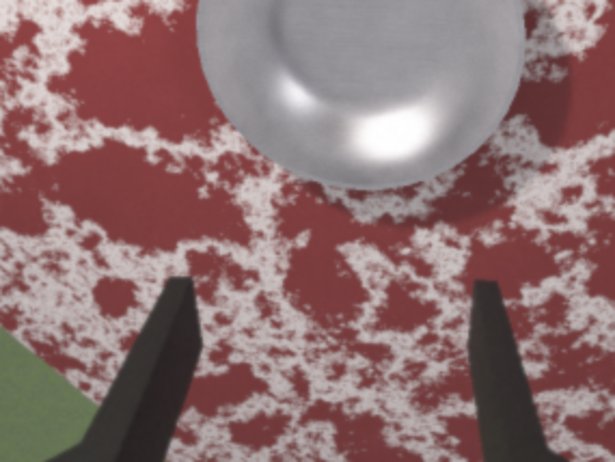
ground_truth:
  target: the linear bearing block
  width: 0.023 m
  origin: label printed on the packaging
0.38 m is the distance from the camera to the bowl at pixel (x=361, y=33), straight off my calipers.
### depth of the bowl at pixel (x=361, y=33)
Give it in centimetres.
The answer is 38cm.

